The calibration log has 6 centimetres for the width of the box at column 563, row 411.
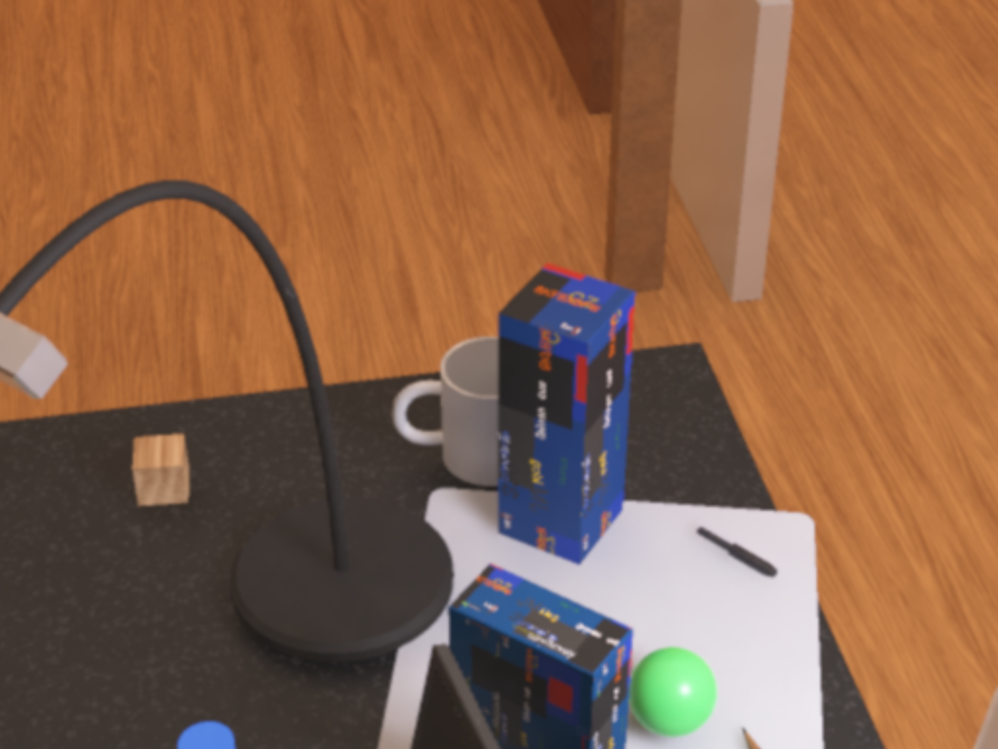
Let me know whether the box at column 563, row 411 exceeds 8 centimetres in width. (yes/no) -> no
